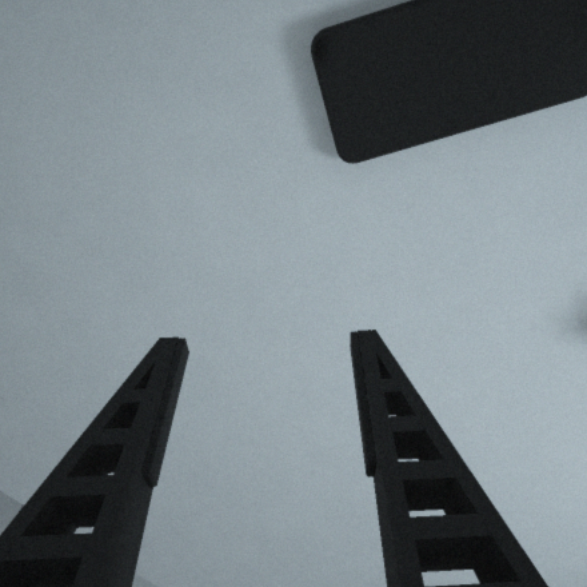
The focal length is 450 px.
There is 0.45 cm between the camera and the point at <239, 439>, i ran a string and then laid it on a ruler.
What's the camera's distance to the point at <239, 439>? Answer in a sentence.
That 0.45 cm doesn't fit this picture. I'd estimate 0.453 meters.
